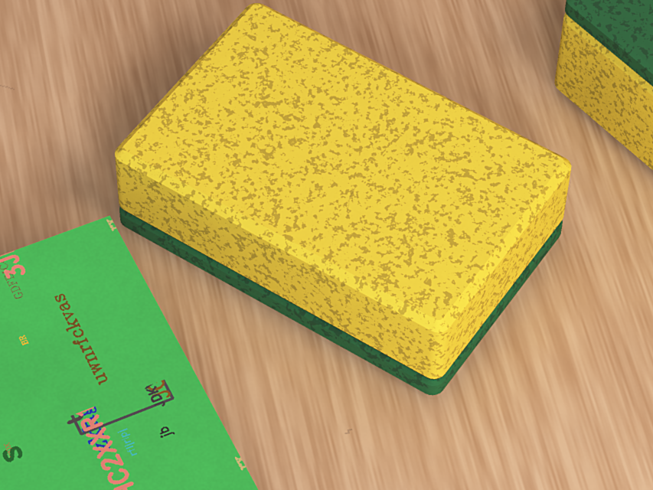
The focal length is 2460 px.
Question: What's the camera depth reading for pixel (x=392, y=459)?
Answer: 56.9 centimeters

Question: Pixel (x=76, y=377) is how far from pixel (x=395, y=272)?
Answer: 7.7 centimeters

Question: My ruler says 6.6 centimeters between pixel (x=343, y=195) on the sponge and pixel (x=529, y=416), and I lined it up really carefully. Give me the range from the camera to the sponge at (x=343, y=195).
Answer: 56.4 centimeters

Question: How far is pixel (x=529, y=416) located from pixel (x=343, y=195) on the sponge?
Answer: 6.6 centimeters

